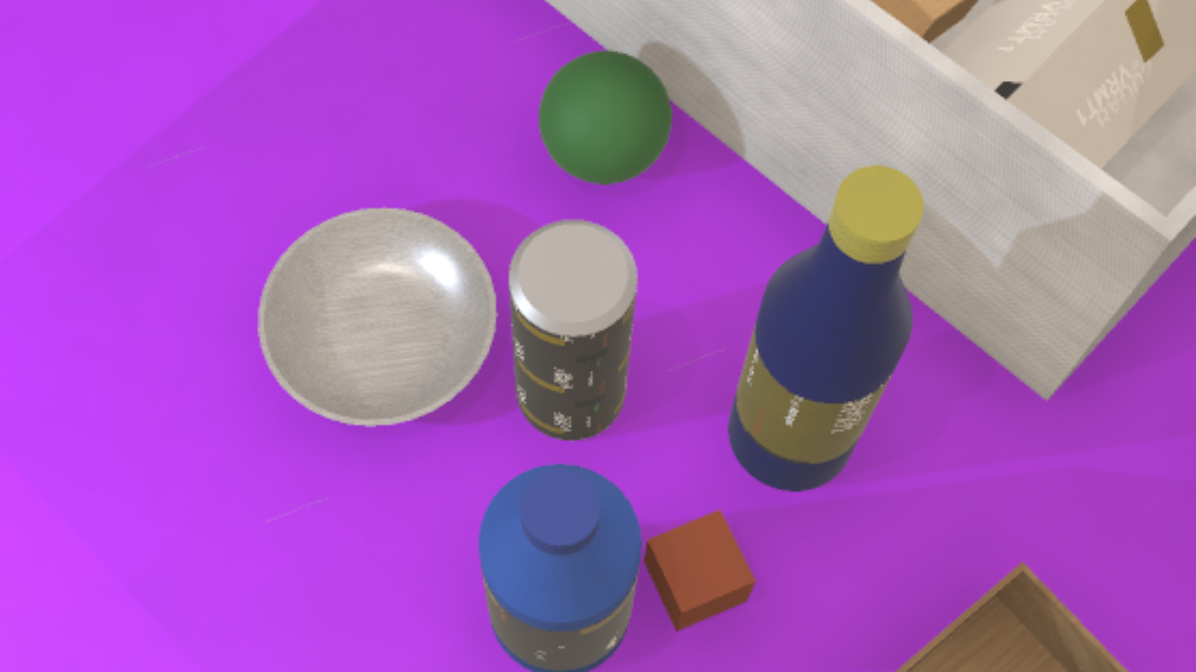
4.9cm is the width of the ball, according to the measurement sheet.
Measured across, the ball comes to 4.9cm.
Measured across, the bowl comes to 8.7cm.
